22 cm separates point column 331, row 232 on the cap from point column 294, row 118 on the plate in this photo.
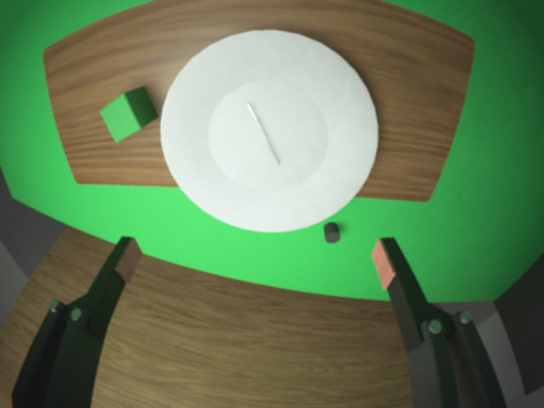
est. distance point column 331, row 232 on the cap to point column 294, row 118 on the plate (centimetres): 22
